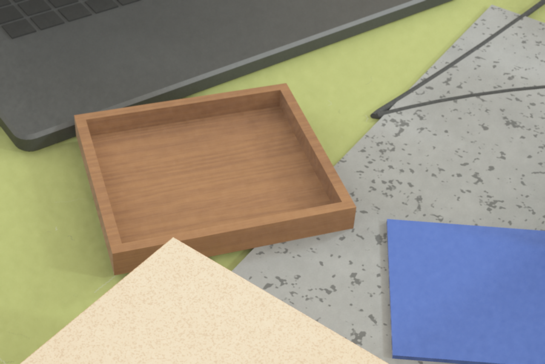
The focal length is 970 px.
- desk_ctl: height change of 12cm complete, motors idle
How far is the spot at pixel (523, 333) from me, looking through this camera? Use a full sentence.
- Seen from the camera, the spot at pixel (523, 333) lies at a depth of 44.2cm.
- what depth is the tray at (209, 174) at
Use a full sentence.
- The distance from the camera to the tray at (209, 174) is 51.3cm.
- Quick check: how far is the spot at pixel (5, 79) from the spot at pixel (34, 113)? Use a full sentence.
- The 3D distance between the spot at pixel (5, 79) and the spot at pixel (34, 113) comes to 3.9cm.
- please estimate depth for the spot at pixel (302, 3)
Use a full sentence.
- The camera depth at the spot at pixel (302, 3) is 63.9cm.
